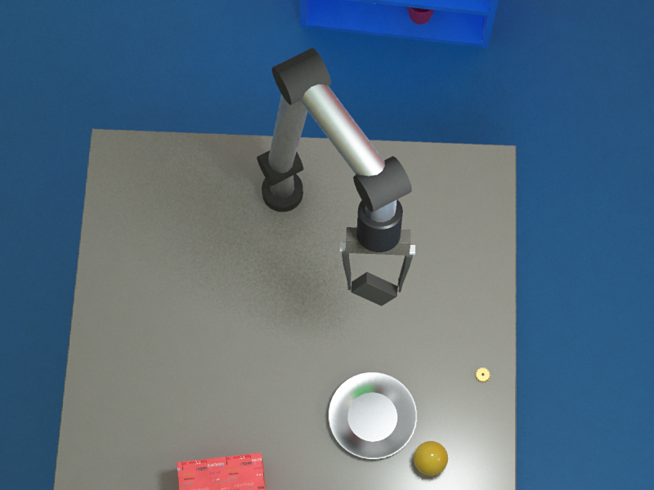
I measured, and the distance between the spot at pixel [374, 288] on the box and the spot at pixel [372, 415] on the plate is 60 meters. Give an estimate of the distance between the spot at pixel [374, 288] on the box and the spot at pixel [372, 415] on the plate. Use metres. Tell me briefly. About 0.41 meters, going by the photo. Is 60 meters a typo?
